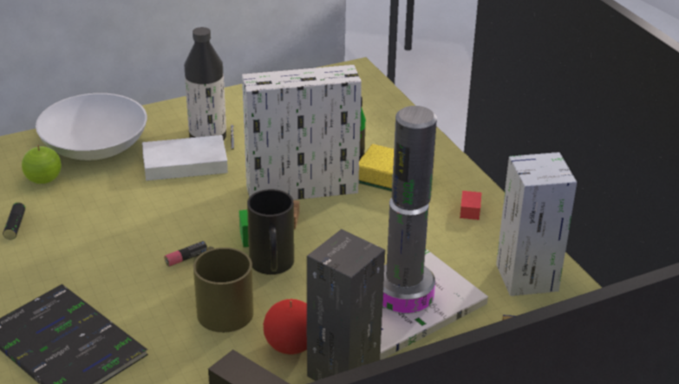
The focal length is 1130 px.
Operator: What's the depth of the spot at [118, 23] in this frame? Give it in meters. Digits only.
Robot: 2.09
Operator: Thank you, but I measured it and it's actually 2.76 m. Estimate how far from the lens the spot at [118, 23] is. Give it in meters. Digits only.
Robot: 2.76
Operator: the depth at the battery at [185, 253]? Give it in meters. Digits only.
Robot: 2.23
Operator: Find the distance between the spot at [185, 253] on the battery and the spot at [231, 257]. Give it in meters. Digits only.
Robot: 0.17
